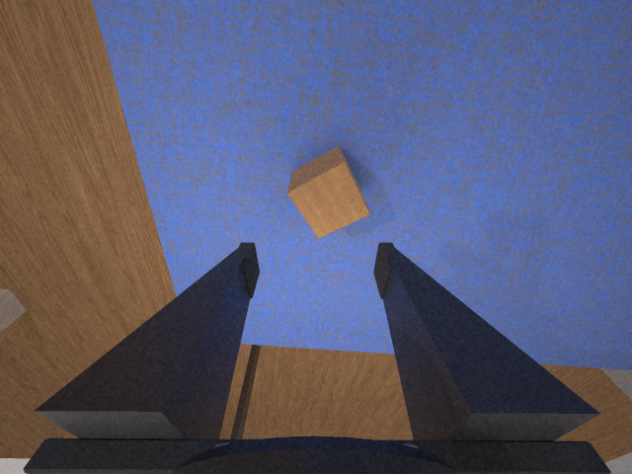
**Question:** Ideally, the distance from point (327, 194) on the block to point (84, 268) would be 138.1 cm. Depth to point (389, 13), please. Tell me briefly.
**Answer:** Relative to the camera, point (389, 13) sits at a depth of 15.9 cm.

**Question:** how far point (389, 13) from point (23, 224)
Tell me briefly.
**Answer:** The 3D distance between point (389, 13) and point (23, 224) comes to 178.5 cm.

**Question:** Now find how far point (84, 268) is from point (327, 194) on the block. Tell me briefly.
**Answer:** The distance from point (327, 194) on the block to point (84, 268) is 173.1 cm.

